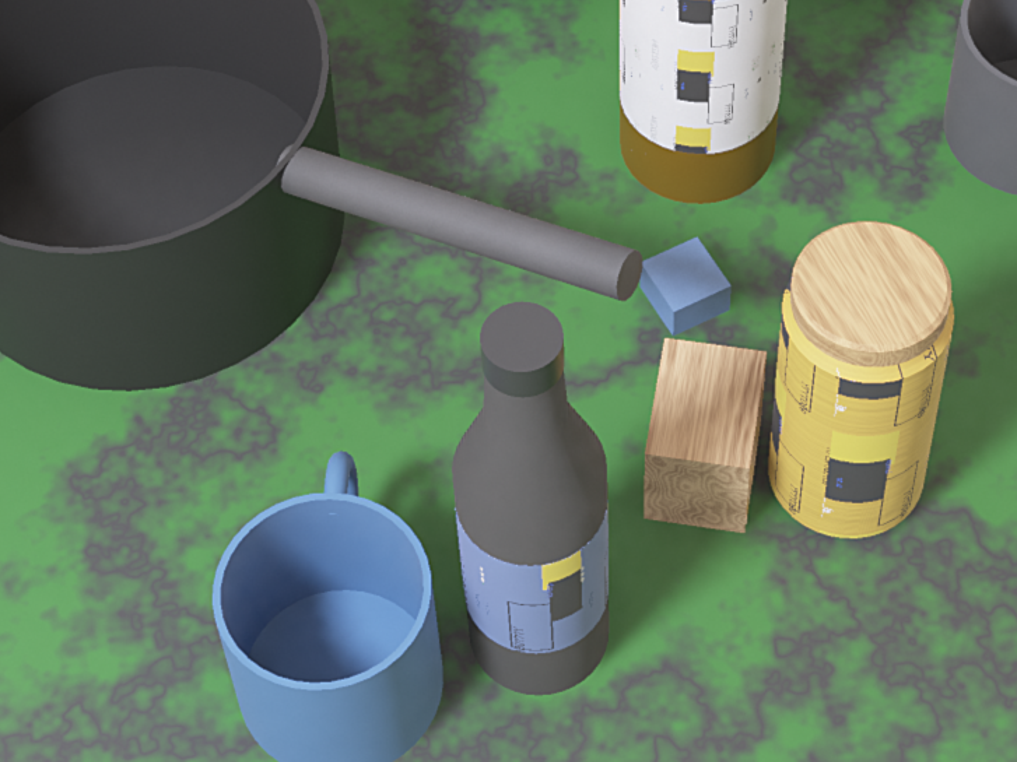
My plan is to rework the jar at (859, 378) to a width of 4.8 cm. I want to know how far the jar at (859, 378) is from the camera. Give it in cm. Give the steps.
Physical size ≈ 6.5 cm
Opposite edges: (777, 366), (939, 393)
Apparent size = sqrt((939 - 777)^2 + (393 - 366)^2) = 164 px
Focal length ≈ 2530 px
Depth = focal length * physical size / apparent size = 2530 * 6.5 / 164 = 100.3 cm
